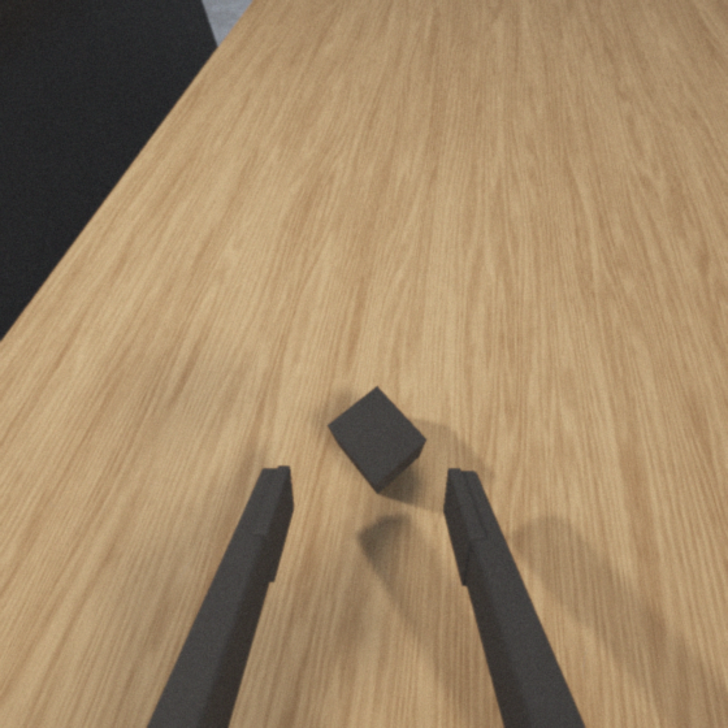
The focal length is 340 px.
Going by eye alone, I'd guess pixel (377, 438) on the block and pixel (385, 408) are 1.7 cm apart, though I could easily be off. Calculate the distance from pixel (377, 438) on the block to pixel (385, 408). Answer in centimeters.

1.5

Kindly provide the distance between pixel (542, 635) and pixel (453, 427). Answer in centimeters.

11.5

